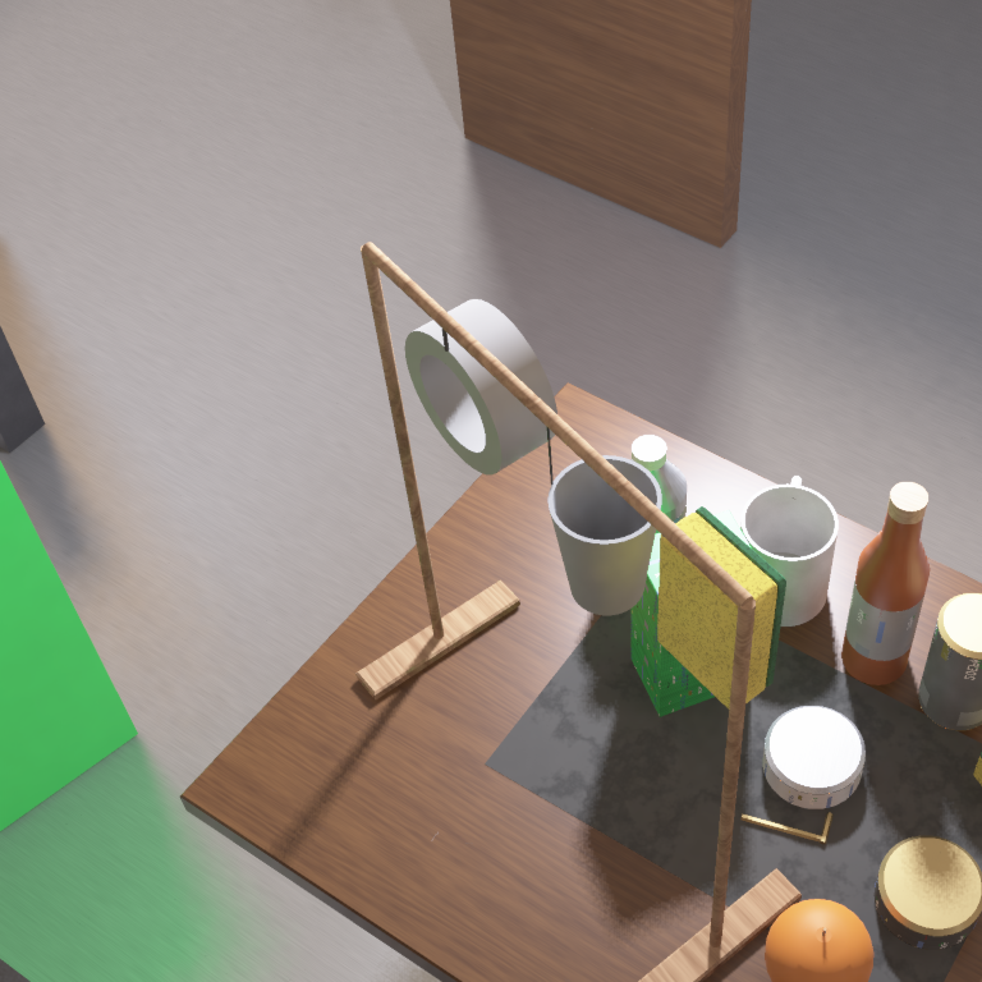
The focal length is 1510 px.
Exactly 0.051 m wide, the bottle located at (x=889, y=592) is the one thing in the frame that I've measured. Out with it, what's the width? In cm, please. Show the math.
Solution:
Actual size = 5.1 cm (from the question)
So the width is 5.1 cm.
